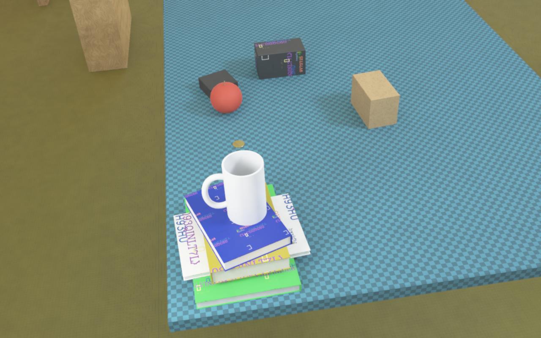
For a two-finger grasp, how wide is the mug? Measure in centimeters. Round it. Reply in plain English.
Width-wise, the mug comes in at 10 centimeters.
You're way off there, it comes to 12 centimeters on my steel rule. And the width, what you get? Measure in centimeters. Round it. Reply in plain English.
In reality, the mug is 12 centimeters wide.
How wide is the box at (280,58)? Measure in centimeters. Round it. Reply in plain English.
Width-wise, the box at (280,58) comes in at 15 centimeters.
